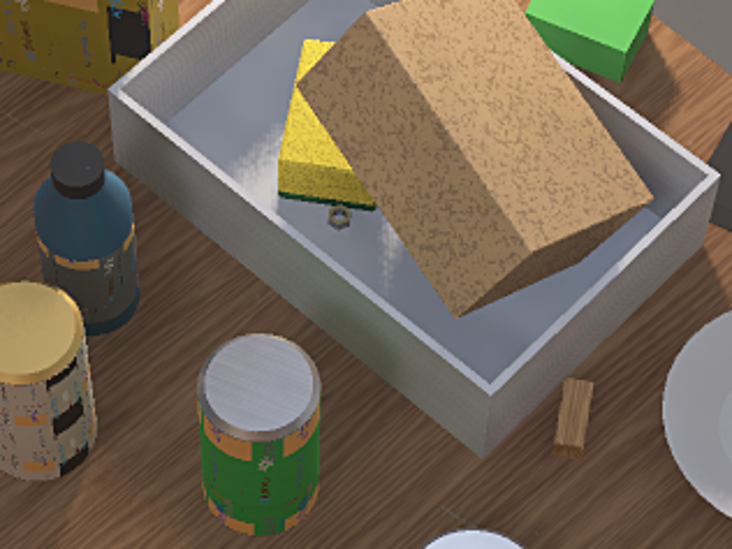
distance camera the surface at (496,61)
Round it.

1.5 metres.

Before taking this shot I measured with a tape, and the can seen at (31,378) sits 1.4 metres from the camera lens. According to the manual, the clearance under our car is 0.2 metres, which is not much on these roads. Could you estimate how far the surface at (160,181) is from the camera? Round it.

1.6 metres.

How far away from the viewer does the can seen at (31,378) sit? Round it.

1.4 metres.

